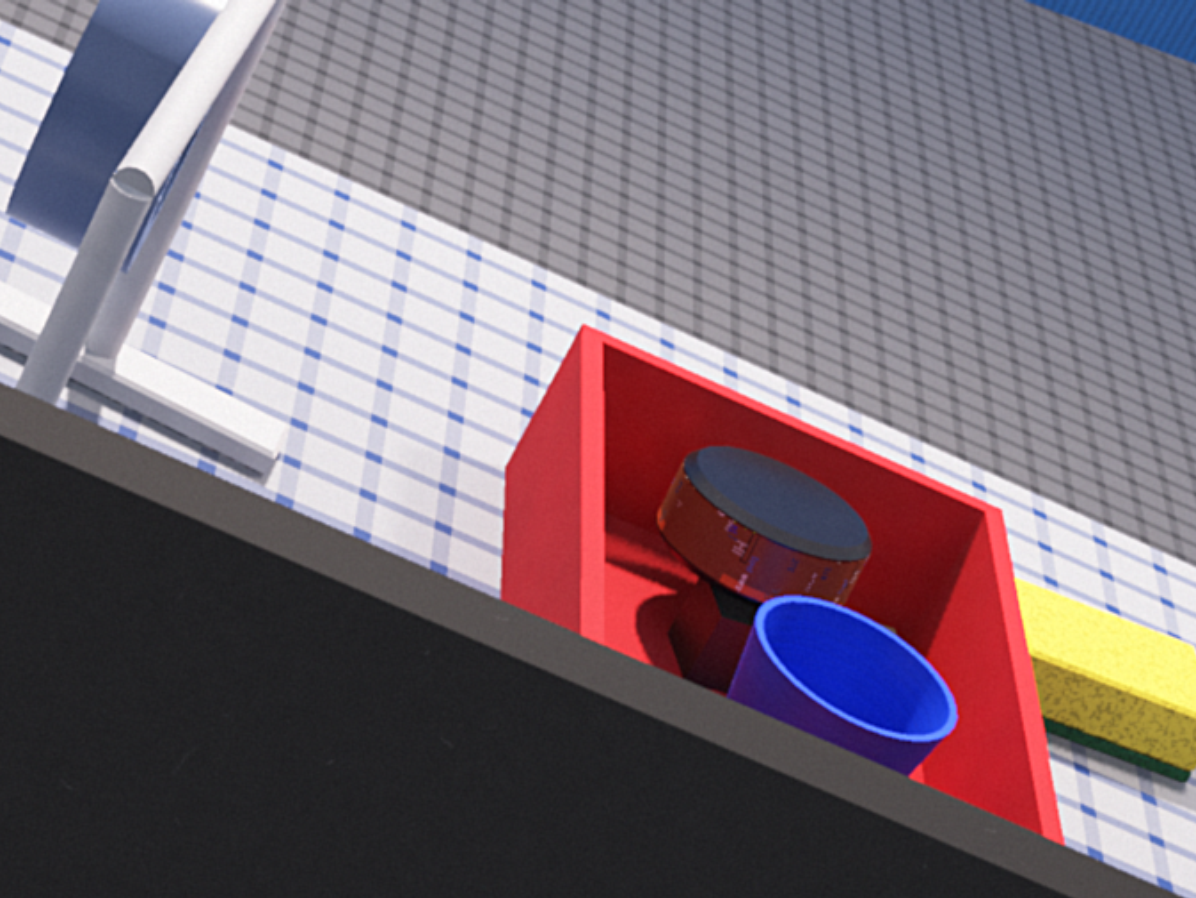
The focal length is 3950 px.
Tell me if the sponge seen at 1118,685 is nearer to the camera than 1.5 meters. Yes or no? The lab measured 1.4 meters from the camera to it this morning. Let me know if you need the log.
yes

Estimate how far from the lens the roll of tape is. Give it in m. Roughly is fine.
1.1

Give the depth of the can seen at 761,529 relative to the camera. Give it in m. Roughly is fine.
1.3

